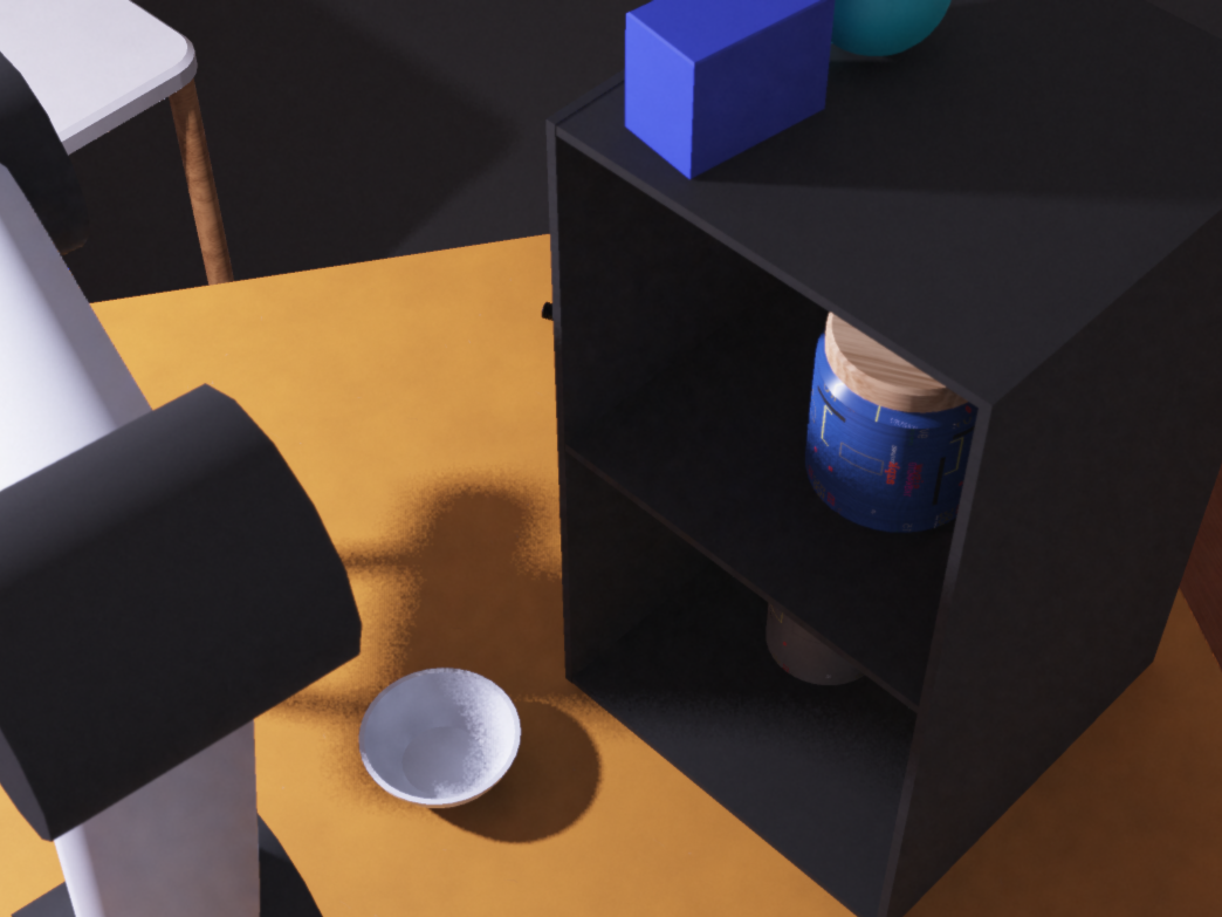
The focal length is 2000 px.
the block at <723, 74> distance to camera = 0.79 meters
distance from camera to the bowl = 1.13 meters
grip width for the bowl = 0.08 meters
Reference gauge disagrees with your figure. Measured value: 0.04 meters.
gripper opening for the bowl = 0.04 meters
